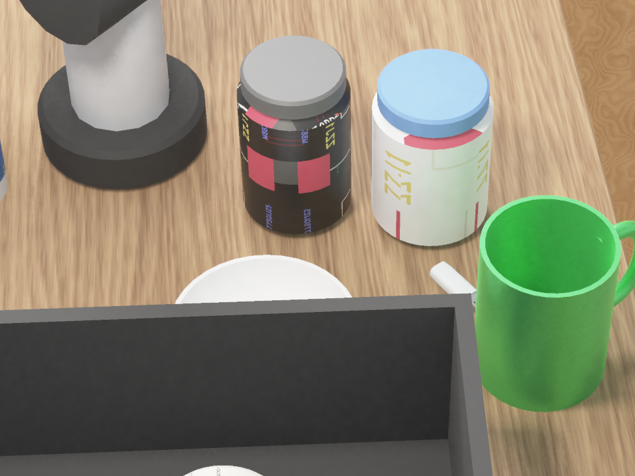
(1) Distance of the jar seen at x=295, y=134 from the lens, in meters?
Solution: about 1.178 m
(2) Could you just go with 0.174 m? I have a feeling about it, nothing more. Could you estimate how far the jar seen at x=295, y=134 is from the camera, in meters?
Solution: about 1.178 m
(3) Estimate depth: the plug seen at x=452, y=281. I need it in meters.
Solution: about 1.205 m
